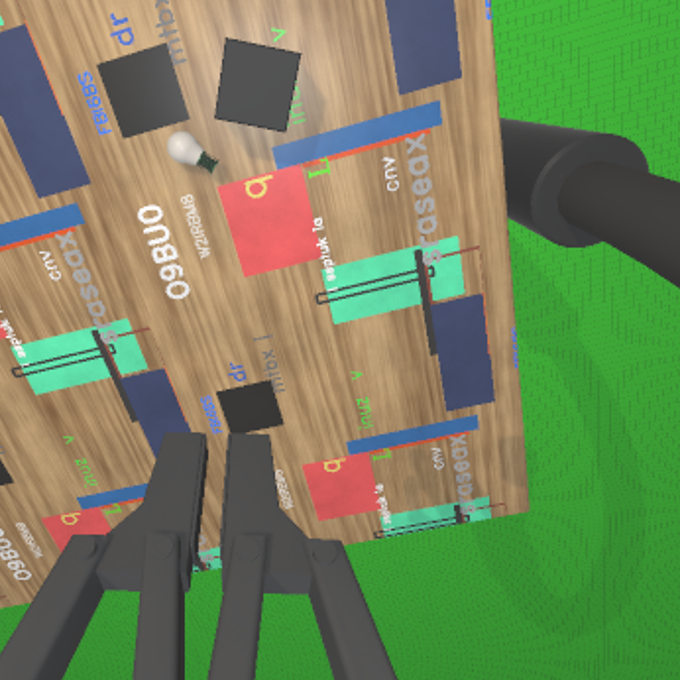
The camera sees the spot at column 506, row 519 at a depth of 1613 mm.
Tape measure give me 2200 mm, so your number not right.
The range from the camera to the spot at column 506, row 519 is 2200 mm.
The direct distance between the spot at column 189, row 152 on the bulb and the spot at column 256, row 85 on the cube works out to 103 mm.
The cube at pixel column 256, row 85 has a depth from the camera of 436 mm.
